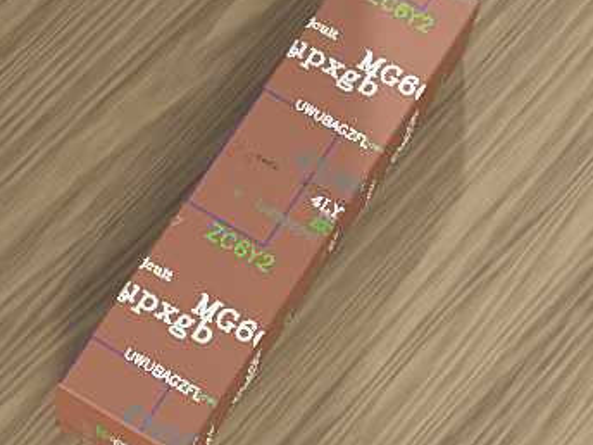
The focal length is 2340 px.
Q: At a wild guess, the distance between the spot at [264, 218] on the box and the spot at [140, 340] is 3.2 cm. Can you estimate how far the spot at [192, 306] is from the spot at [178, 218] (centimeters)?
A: 3 cm.
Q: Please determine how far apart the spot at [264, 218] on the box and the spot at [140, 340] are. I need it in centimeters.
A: 5.7 cm.
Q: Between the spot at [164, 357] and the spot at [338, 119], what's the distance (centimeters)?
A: 10 cm.
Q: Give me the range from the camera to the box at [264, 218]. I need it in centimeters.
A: 73.5 cm.
